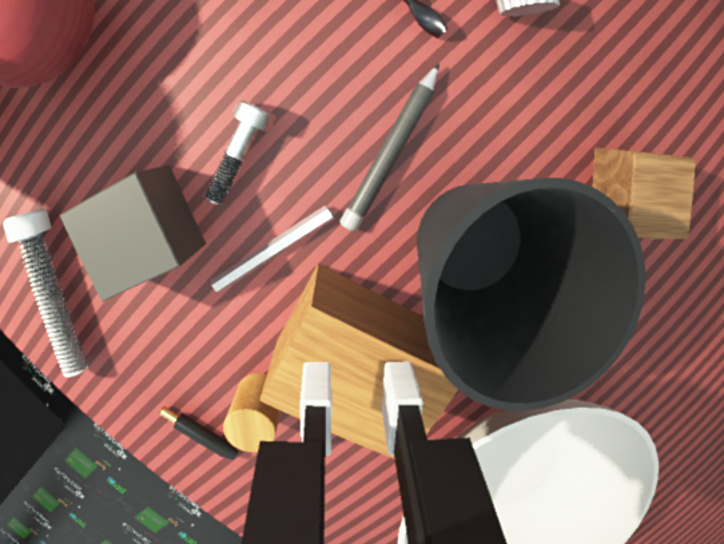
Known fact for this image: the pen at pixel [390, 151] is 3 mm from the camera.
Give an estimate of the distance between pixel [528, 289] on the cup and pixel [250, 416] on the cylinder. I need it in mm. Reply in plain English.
It comes to 139 mm.
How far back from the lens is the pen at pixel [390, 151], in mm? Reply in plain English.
3 mm can't be right. It looks like about 211 mm.
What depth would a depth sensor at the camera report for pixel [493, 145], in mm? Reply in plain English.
About 221 mm from the camera.
